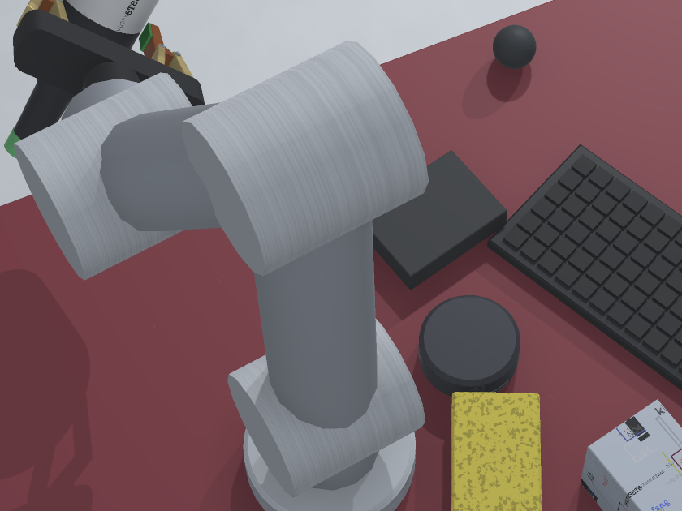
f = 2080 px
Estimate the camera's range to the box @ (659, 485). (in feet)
5.3
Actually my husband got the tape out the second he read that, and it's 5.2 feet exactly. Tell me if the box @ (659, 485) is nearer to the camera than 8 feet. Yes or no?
Yes
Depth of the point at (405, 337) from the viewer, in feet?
5.7
